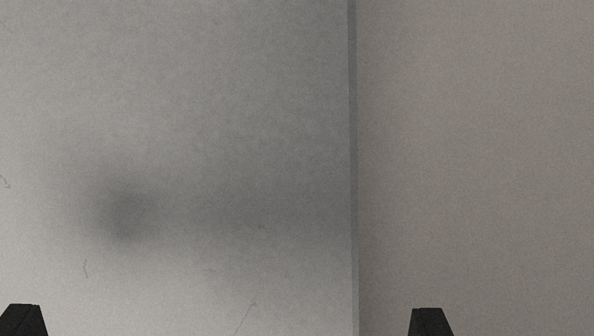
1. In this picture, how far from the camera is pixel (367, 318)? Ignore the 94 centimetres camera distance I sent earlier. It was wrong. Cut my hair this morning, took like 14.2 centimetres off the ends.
about 117.8 centimetres
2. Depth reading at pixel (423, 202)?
about 103 centimetres
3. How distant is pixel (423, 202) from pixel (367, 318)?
about 32.4 centimetres
